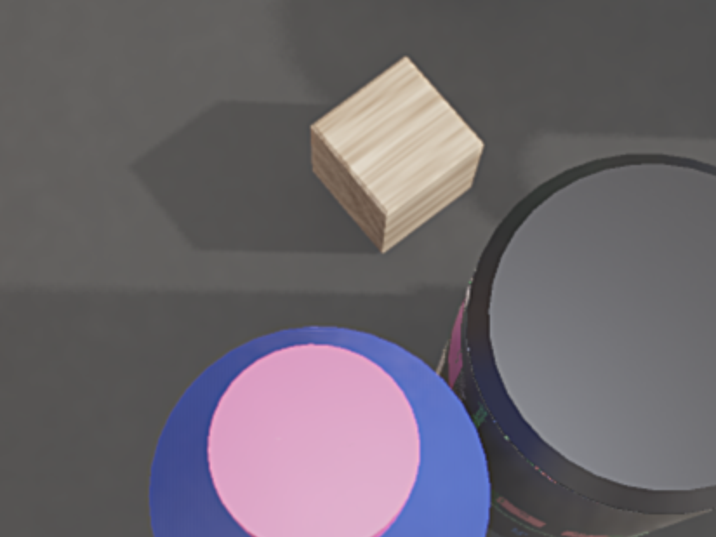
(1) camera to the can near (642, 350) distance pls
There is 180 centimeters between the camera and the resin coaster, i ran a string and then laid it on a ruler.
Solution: approx. 24 centimeters
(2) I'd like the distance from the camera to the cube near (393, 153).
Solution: approx. 33 centimeters
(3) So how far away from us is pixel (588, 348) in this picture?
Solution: approx. 24 centimeters
